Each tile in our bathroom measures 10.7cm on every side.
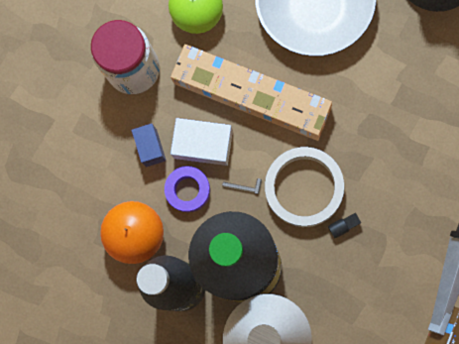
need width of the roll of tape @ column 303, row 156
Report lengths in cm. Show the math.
Depth: about 116.8 cm
Edges: (265, 187), (343, 187)
Size in pixels = 343 - 265 = 78 px
Focal length: about 950 px
Physical size = depth * size in pixels / focal length = 116.8 * 78 / 950 = 9.6 cm
